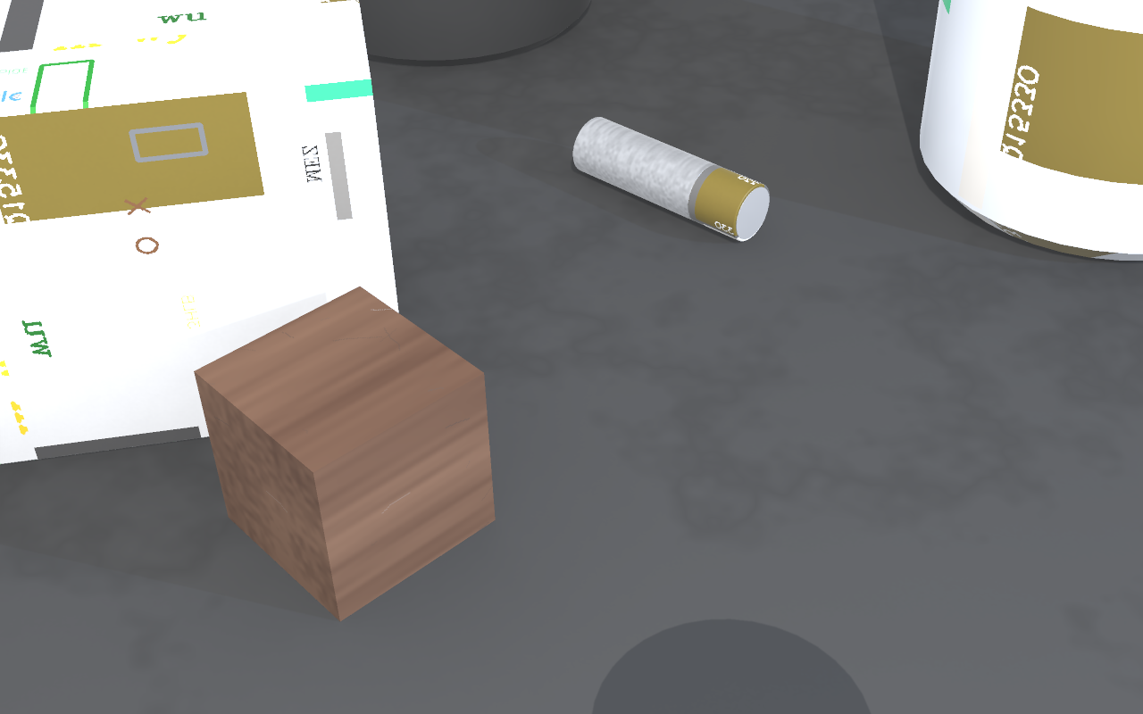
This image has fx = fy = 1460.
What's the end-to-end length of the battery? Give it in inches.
2
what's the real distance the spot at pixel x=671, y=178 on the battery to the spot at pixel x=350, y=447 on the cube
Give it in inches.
5.3
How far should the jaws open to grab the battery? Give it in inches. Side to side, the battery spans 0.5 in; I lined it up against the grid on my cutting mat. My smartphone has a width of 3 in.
0.5
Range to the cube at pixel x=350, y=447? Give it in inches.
8.5
